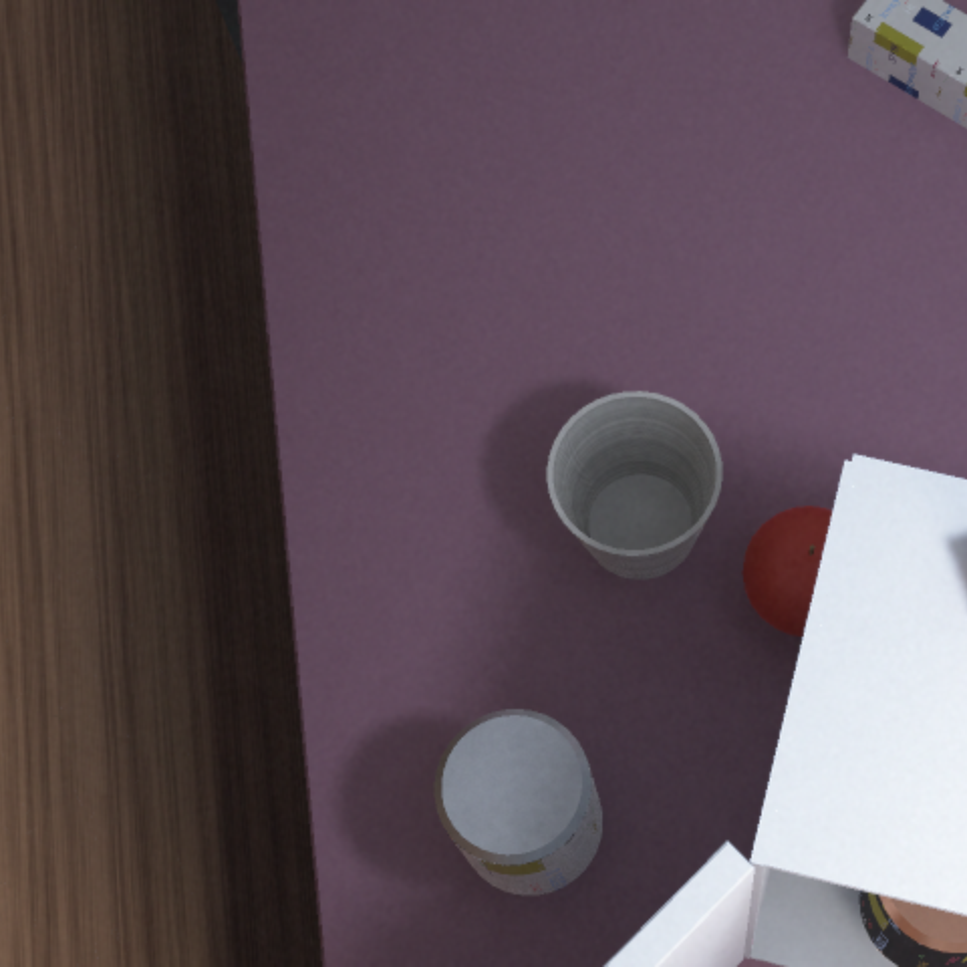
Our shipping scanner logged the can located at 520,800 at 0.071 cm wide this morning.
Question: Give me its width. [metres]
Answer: Roughly 0.071 metres. The 0.071 cm figure must have the wrong number or unit.

